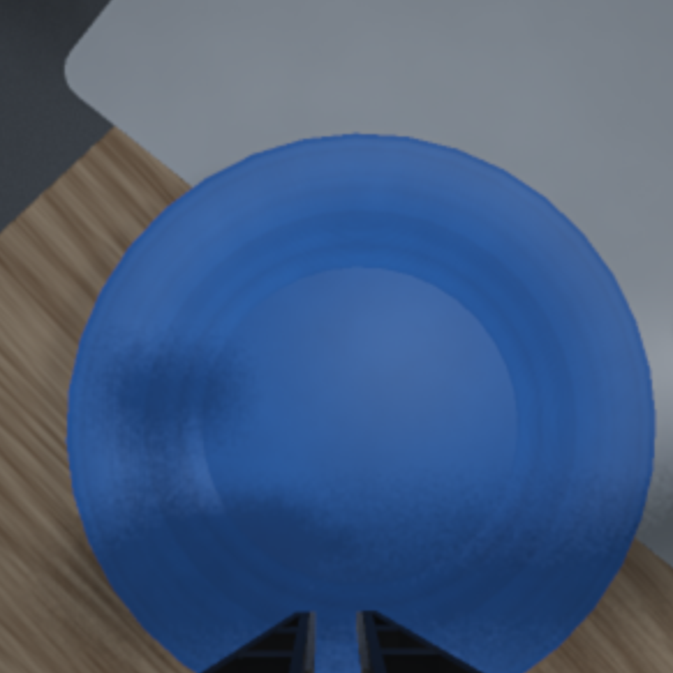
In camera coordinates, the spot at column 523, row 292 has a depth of 25.9 centimeters.
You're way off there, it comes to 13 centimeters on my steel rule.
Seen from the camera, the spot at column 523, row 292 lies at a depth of 13 centimeters.
